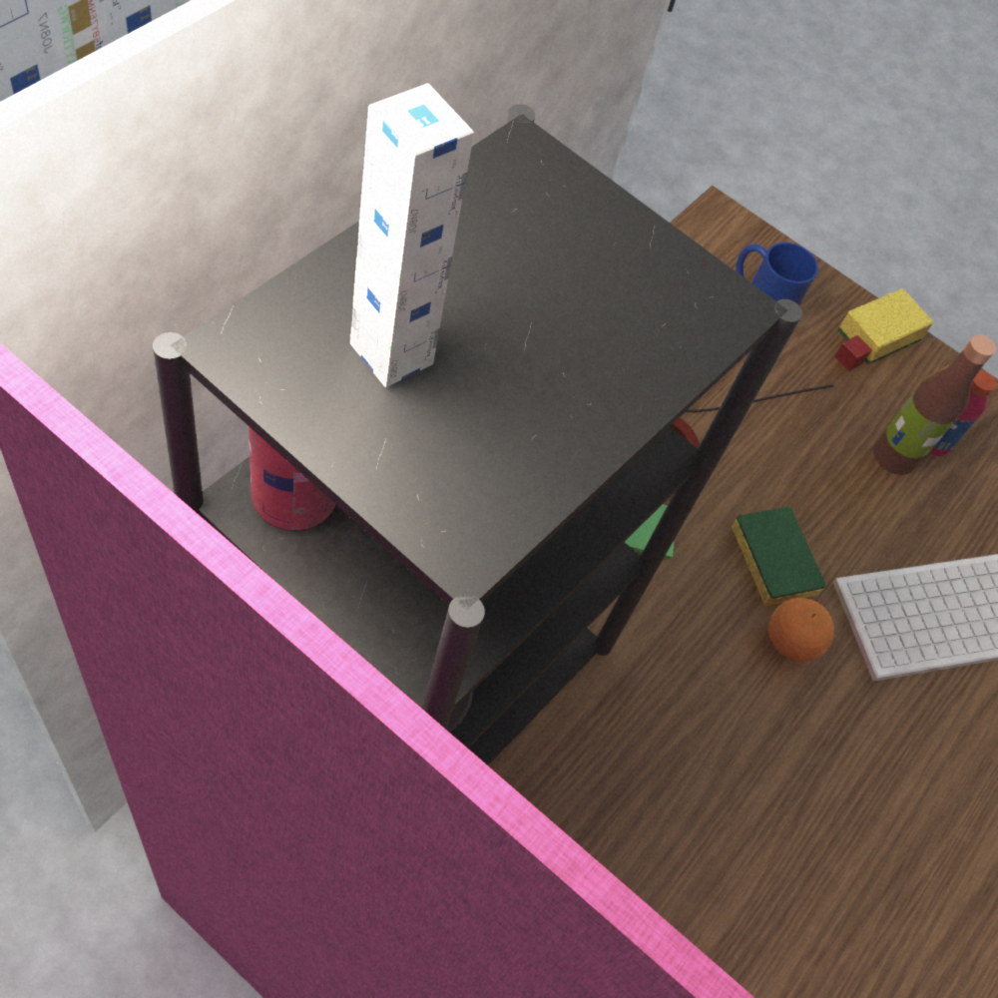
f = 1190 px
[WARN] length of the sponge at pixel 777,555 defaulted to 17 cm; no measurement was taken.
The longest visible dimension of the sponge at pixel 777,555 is 11 cm.
